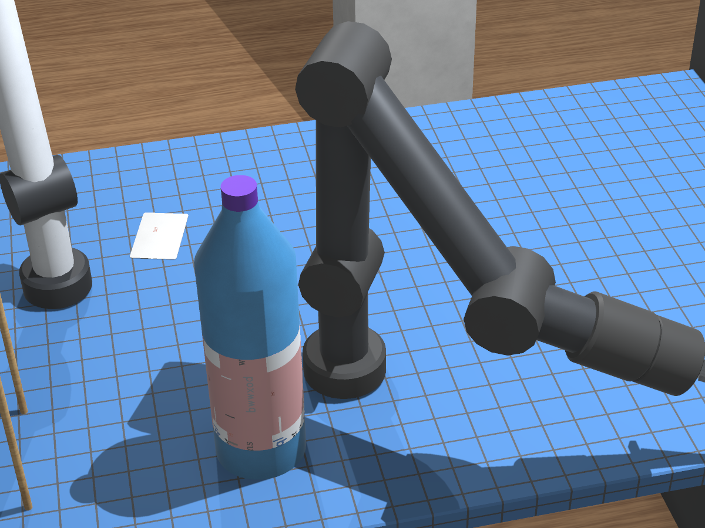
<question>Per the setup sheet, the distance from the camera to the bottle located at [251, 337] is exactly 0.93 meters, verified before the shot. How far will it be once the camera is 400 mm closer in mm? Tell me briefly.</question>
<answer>It works out to 530 mm.</answer>
